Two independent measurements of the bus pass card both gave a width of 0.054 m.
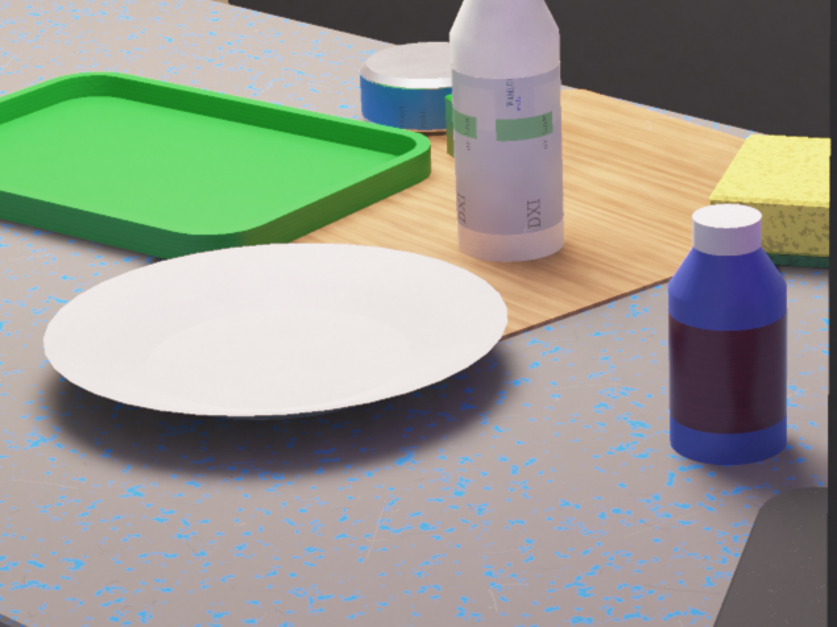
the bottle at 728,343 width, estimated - 0.05 m
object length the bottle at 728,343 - 0.11 m
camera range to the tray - 1.69 m
